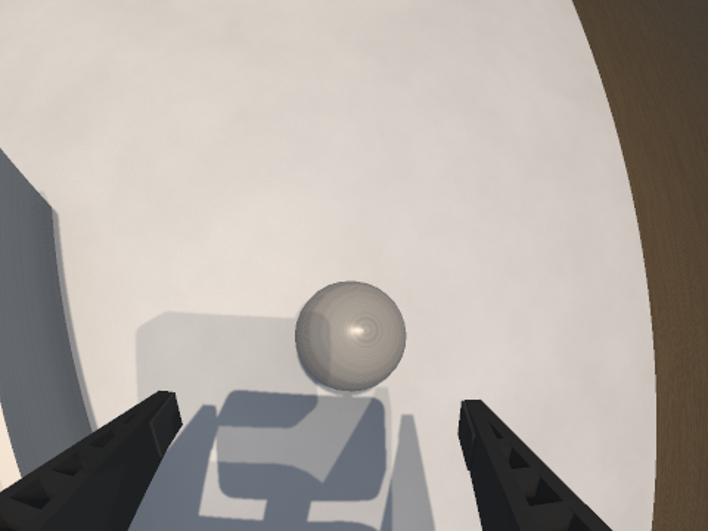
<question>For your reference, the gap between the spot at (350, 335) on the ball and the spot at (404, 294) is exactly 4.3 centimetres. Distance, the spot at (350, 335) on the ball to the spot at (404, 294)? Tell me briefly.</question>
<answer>4.3 centimetres</answer>
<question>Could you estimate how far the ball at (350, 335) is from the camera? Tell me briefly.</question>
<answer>The depth is 10.1 centimetres.</answer>
